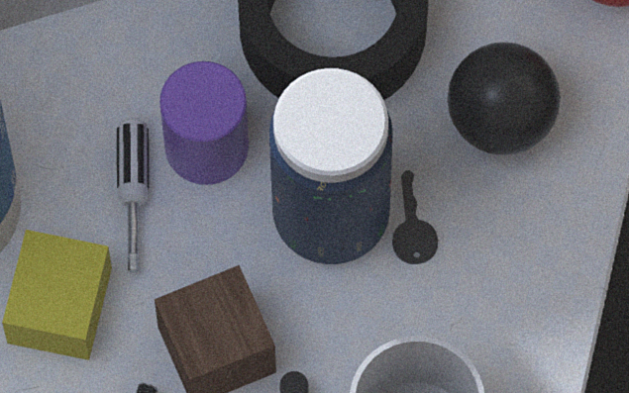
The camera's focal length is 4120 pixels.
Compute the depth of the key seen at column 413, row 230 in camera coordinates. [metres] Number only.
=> 2.37
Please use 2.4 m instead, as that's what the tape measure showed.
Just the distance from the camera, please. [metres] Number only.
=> 2.4
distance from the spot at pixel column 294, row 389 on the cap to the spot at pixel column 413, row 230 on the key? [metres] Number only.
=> 0.12
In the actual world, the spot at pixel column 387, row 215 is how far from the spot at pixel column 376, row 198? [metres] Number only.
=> 0.06
